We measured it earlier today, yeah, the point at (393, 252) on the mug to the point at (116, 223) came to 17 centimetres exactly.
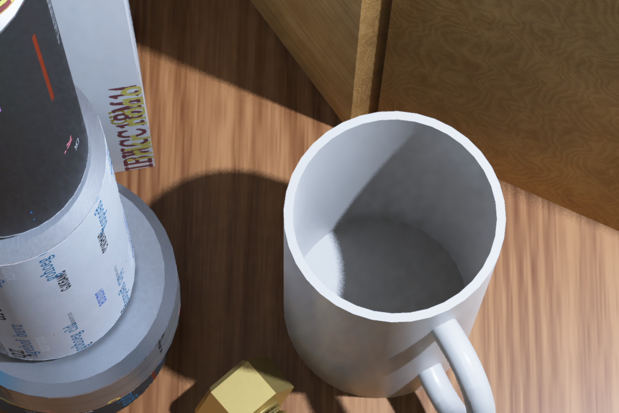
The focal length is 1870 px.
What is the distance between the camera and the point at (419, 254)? approximately 72.2 centimetres
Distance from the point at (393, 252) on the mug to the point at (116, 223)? 17 centimetres
